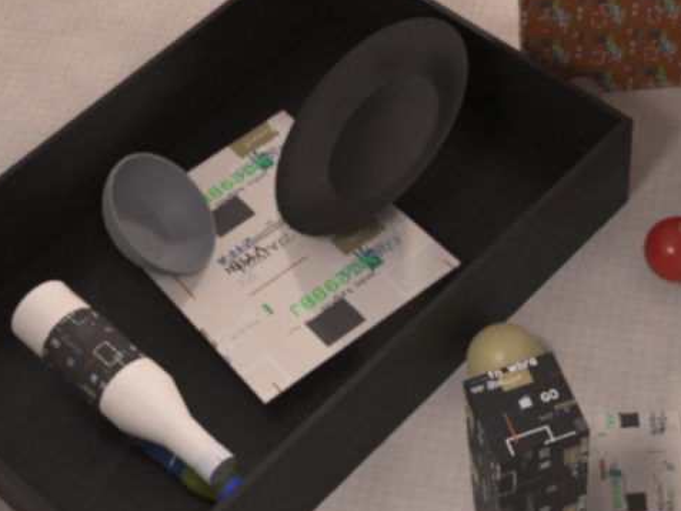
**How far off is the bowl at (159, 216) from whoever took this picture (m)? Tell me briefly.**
About 1.41 metres from the camera.

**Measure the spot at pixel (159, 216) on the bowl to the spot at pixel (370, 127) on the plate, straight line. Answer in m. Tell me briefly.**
Around 0.21 metres.

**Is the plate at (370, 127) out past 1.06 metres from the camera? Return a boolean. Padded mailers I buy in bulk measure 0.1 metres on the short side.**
True

